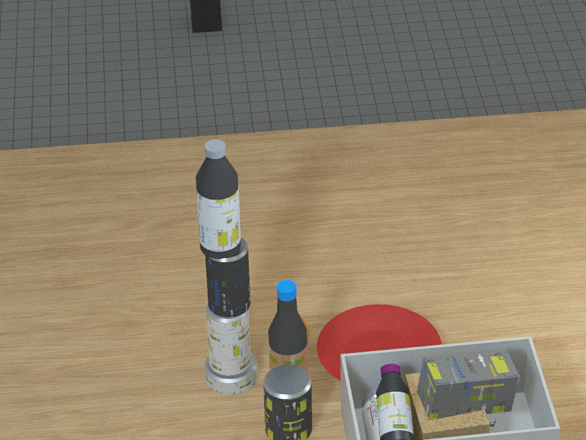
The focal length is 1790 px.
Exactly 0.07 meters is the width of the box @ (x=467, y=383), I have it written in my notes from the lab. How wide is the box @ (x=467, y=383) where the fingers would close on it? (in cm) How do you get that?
Real size = 7.0 cm (as stated)
There's nothing to calculate: the width is 7.0 cm.
